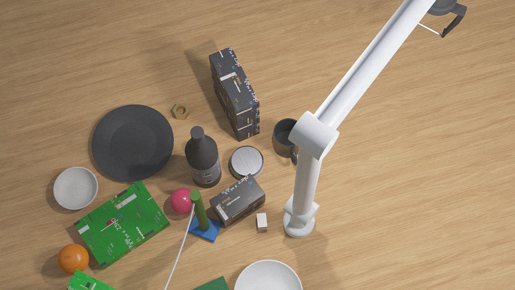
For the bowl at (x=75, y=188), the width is 0.11 m.
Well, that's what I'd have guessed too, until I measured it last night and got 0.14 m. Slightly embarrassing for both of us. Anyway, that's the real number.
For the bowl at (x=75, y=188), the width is 0.14 m.
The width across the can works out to 0.11 m.
